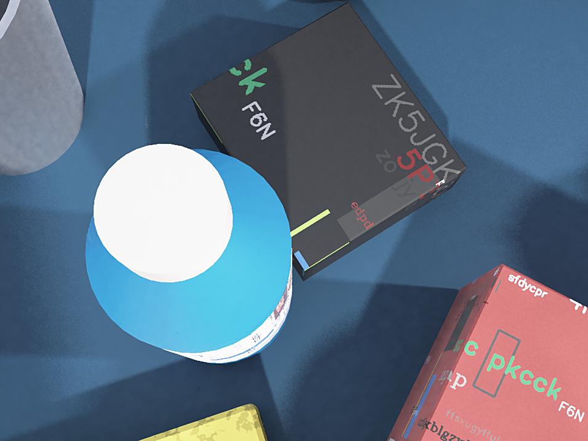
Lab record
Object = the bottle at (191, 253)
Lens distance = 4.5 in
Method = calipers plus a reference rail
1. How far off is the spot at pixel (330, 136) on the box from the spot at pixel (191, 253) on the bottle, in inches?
4 in
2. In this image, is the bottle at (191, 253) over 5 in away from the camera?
no
